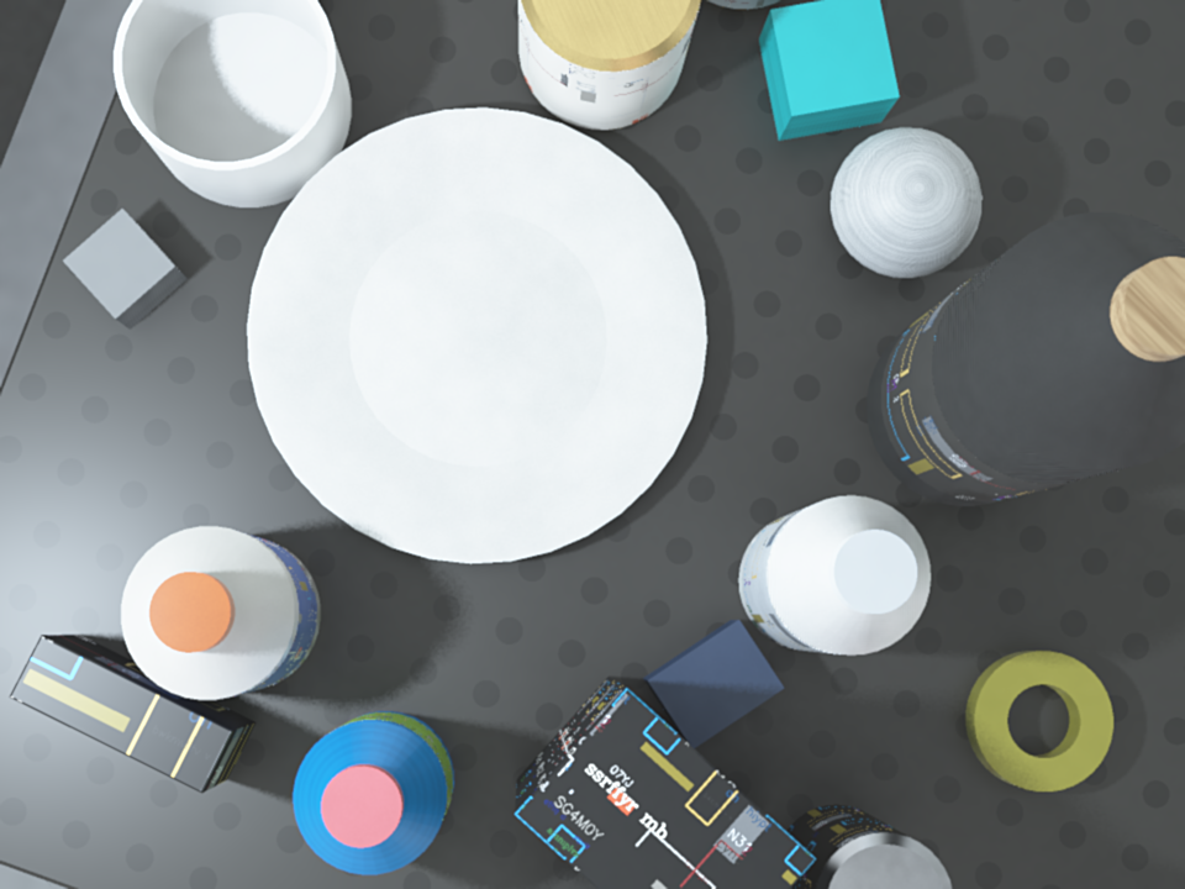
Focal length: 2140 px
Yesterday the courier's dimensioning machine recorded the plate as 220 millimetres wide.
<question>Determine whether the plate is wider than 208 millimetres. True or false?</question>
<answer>true</answer>
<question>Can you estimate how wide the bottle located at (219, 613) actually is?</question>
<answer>about 73 millimetres</answer>
